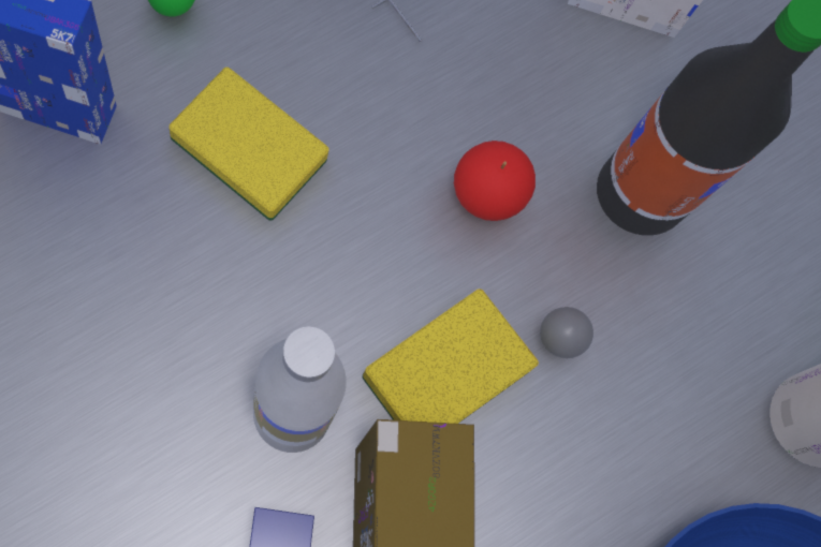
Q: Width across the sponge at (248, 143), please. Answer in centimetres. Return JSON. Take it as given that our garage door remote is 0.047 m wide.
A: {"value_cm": 7.7}
